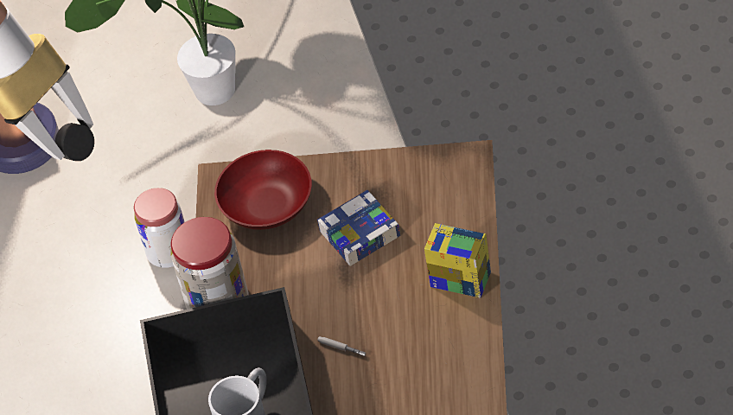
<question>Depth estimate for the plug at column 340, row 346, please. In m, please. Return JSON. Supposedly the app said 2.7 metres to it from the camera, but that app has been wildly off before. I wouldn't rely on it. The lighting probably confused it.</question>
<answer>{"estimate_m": 3.3}</answer>
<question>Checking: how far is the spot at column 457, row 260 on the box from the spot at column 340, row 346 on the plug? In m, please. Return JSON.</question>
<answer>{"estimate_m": 0.2}</answer>
